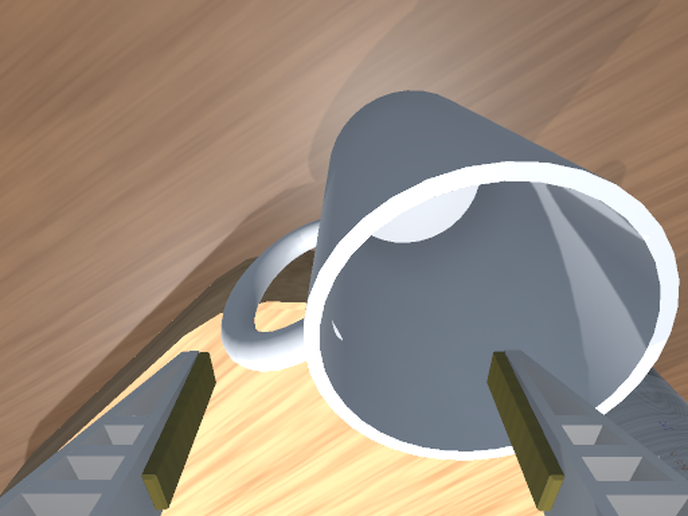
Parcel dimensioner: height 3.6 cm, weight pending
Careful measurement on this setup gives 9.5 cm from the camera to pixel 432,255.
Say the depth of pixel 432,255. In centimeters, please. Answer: 9.5
